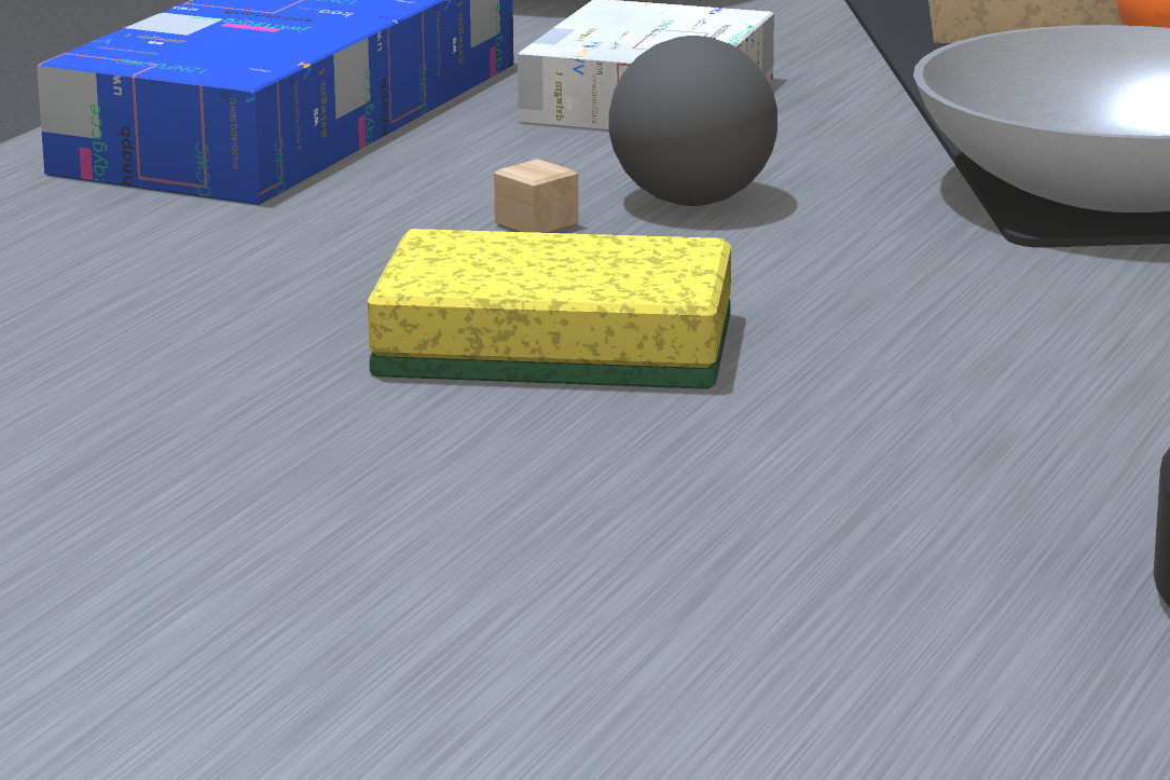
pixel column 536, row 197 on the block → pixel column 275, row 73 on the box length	11 cm
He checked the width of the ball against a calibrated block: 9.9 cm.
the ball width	9.9 cm
